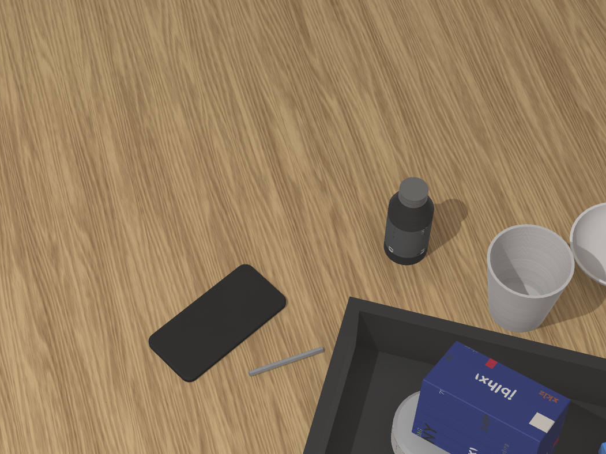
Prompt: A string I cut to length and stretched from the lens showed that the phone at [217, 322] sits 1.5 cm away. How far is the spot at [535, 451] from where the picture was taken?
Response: 1.3 meters

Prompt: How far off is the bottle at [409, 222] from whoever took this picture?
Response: 1.5 meters

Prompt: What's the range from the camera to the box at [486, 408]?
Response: 1.3 meters

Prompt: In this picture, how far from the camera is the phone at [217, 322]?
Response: About 1.5 meters, going by the photo. Is 1.5 cm a typo?

